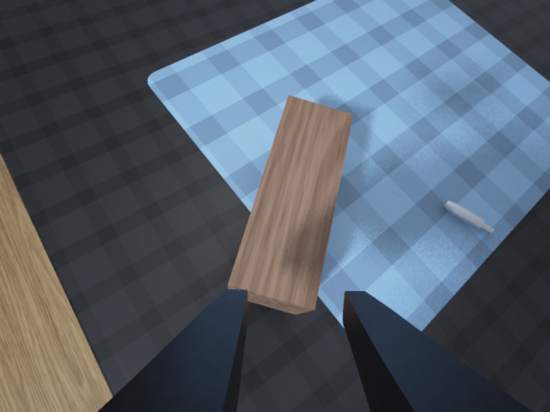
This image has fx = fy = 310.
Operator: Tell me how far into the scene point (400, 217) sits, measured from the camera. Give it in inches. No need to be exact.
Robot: 10 inches
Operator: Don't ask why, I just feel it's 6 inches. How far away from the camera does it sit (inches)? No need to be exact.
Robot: 10 inches
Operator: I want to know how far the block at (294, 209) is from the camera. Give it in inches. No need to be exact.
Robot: 7 inches
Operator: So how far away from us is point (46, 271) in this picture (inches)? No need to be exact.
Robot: 38 inches
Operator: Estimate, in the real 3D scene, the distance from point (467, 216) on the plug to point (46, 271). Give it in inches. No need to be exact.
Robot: 45 inches
